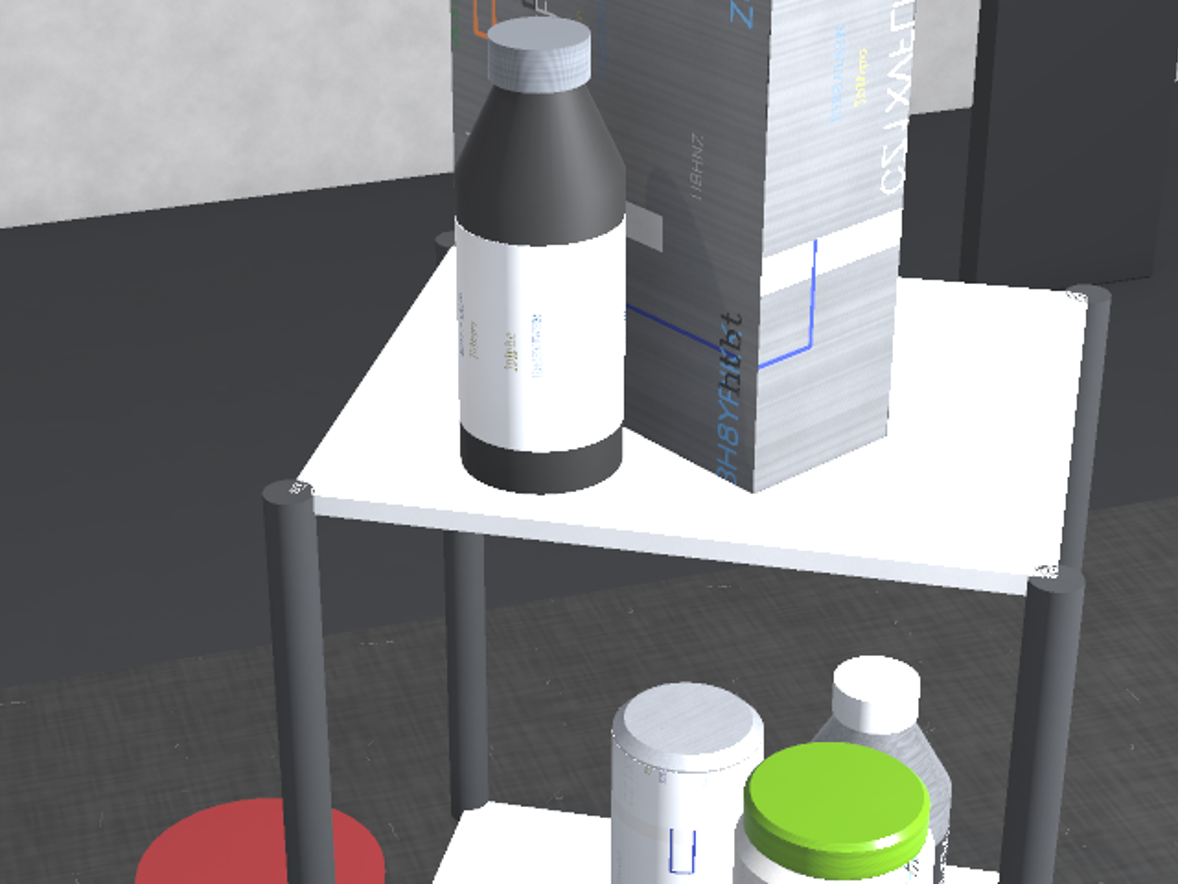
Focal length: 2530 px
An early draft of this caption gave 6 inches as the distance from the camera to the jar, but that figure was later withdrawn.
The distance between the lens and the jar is 32 inches.
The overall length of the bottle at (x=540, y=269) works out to 6 inches.
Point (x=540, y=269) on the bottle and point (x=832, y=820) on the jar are 8 inches apart.
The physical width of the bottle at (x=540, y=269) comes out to 2 inches.
